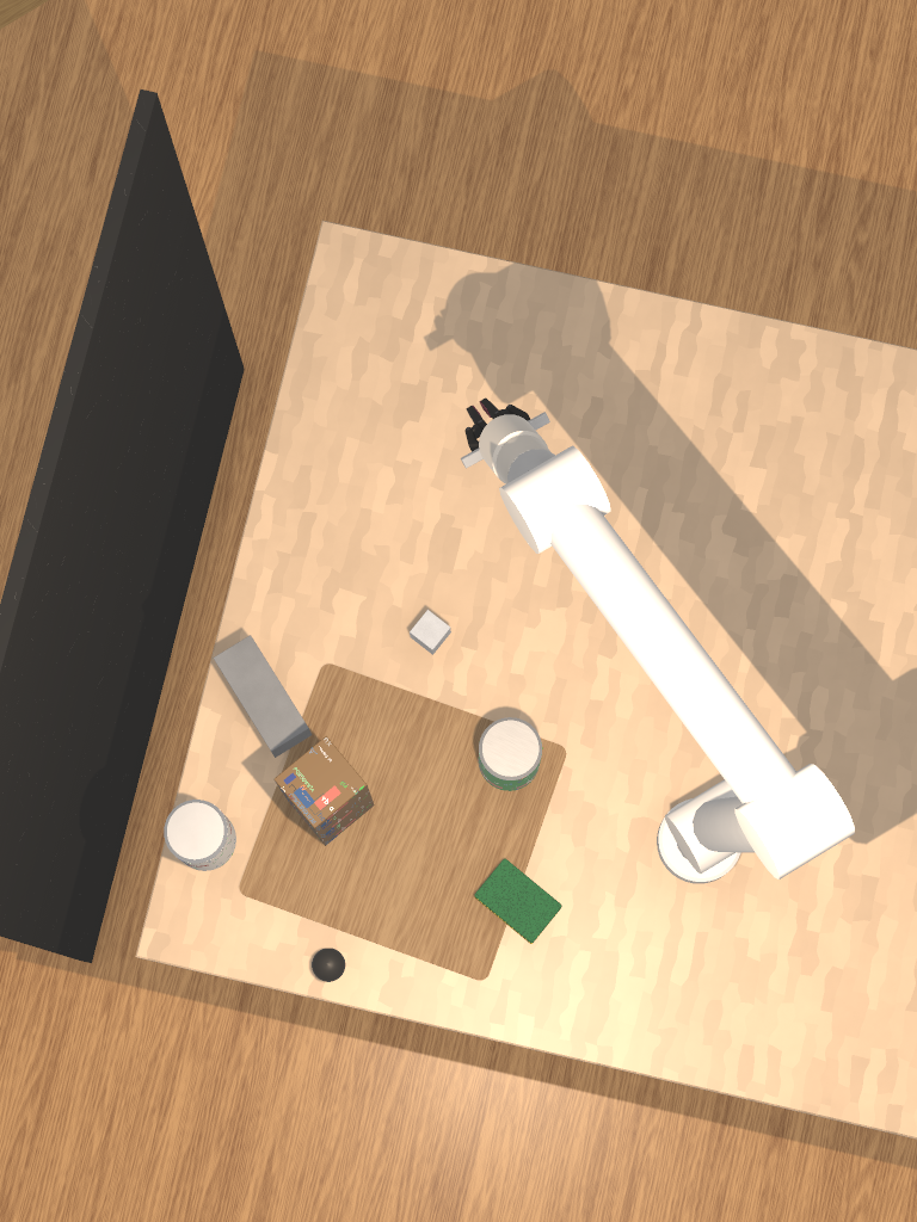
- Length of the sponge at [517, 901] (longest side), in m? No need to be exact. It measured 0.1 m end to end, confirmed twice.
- 0.1 m
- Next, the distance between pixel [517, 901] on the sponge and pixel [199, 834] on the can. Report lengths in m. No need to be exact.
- 0.4 m
